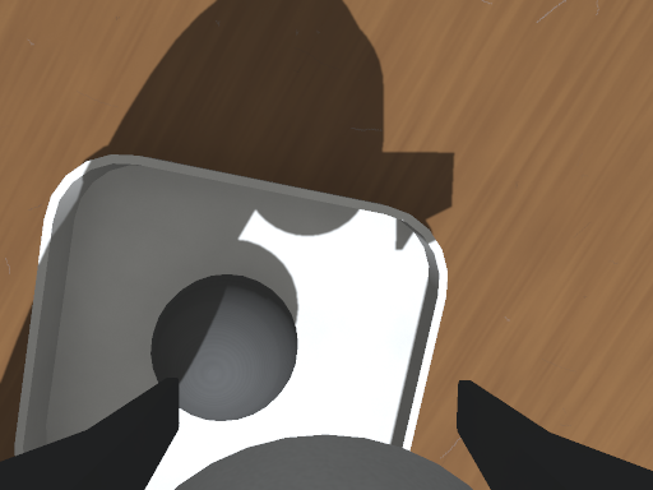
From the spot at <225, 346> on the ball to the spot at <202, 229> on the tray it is 8 cm.
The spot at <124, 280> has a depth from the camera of 25.3 cm.
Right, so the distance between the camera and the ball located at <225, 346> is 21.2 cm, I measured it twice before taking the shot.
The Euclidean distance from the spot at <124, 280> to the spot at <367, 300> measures 14.2 cm.
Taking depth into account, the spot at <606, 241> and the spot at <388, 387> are 15.7 cm apart.
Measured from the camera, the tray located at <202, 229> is 27.6 cm away.
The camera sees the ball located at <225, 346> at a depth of 21.2 cm.
